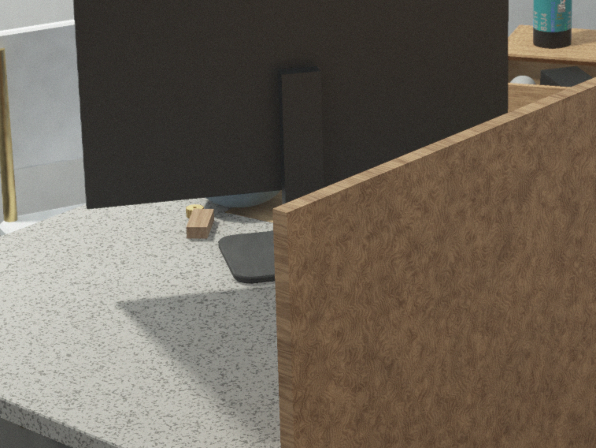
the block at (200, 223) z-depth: 3.41 metres
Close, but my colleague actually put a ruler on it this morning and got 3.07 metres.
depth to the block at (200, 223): 3.07 metres
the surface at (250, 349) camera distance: 2.72 metres
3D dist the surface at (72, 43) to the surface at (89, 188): 1.34 metres
